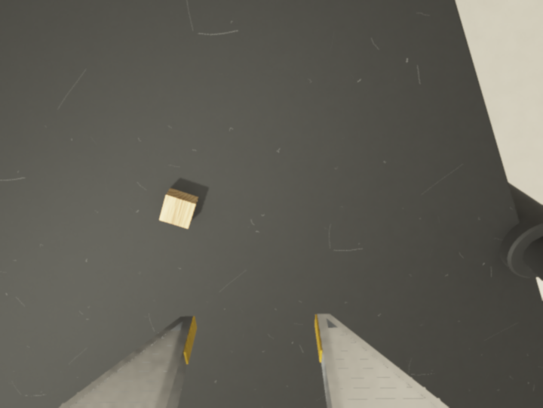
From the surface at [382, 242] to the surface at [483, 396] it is 40.8 cm.
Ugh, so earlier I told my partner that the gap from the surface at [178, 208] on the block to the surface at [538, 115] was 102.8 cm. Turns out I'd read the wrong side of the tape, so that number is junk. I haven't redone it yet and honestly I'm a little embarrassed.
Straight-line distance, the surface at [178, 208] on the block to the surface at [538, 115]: 111.8 cm.
